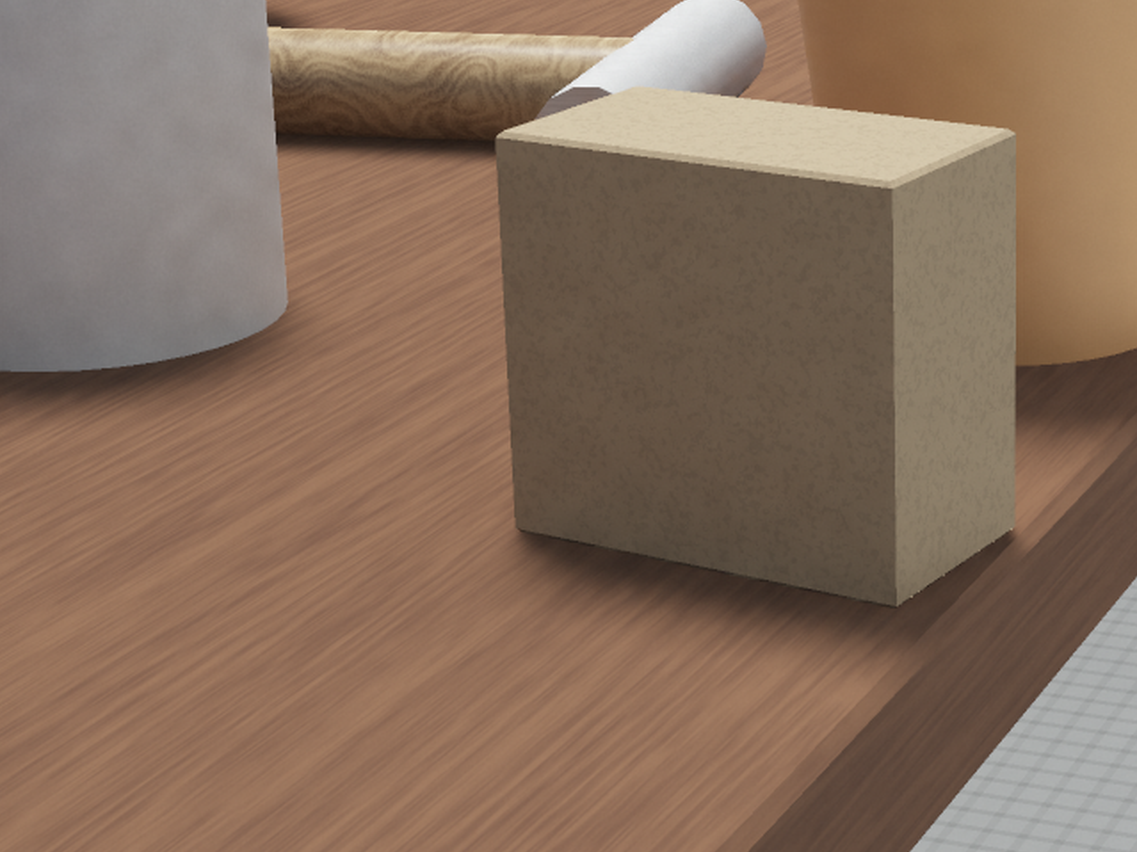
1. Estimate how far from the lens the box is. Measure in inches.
17 inches
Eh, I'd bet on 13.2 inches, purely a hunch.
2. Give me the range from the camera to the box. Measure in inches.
17 inches
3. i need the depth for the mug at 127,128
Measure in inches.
21.1 inches
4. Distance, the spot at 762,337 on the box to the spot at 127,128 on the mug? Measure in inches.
6.4 inches
